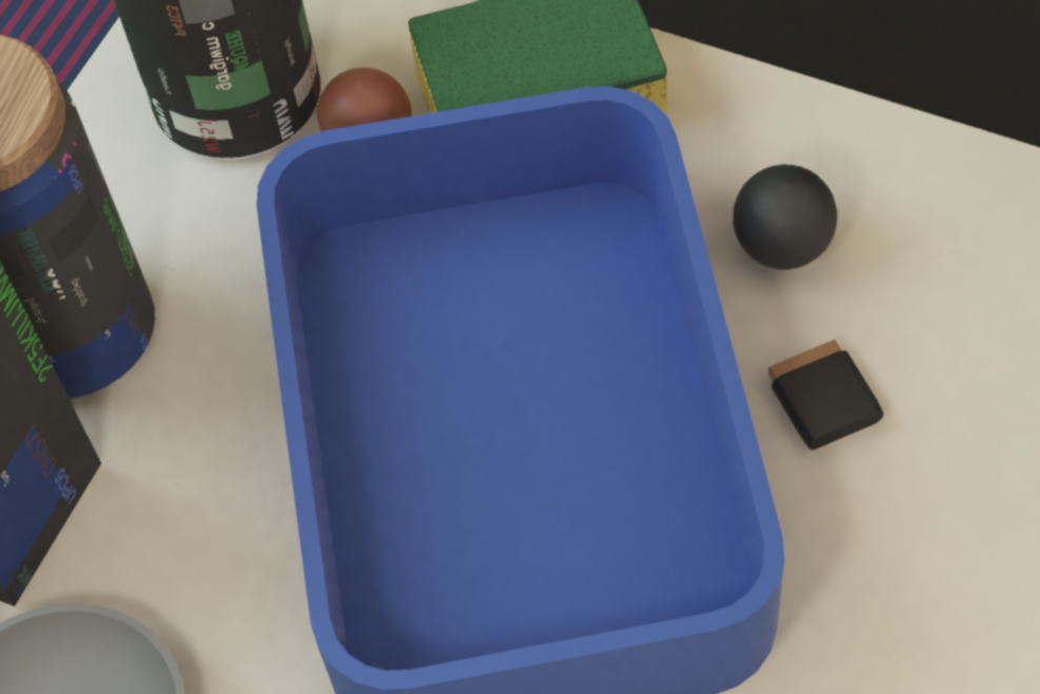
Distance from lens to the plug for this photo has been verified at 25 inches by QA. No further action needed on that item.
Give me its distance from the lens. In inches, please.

25

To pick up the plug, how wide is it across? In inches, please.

1.1

